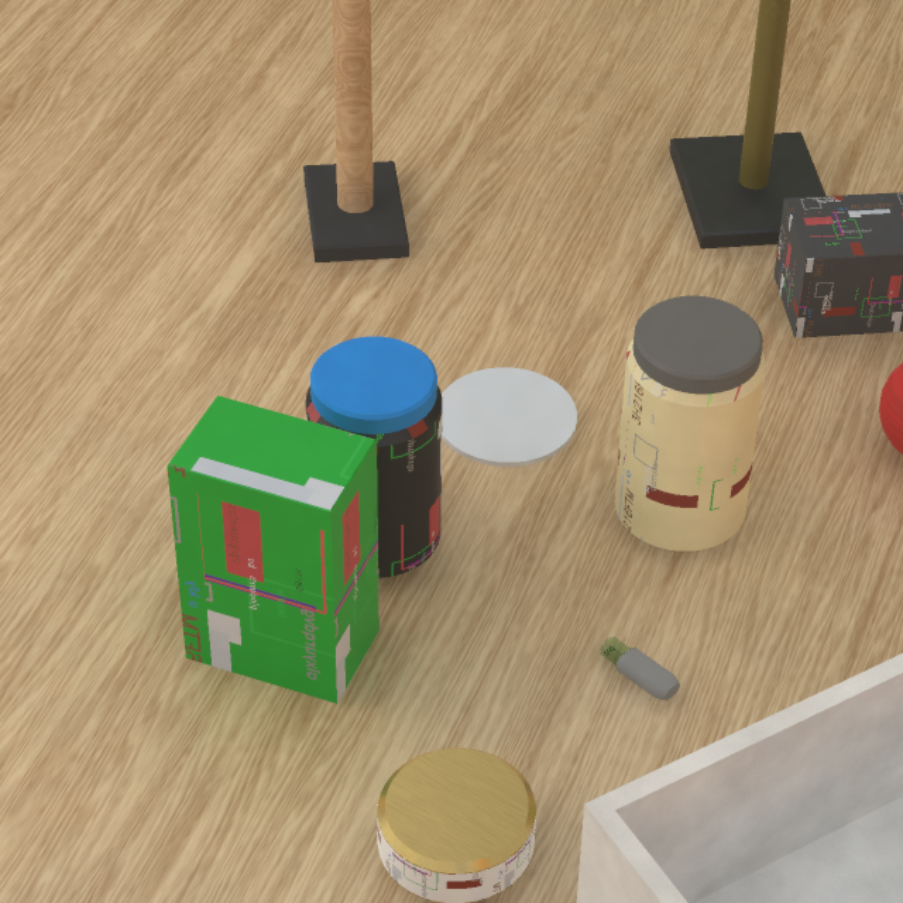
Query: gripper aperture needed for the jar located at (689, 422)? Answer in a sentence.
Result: For the jar located at (689, 422), the width is 0.08 metres.
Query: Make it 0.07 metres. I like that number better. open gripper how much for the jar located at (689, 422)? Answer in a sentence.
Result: Measured across, the jar located at (689, 422) comes to 0.08 metres.
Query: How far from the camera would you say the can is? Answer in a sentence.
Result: The range from the camera to the can is 1.24 metres.
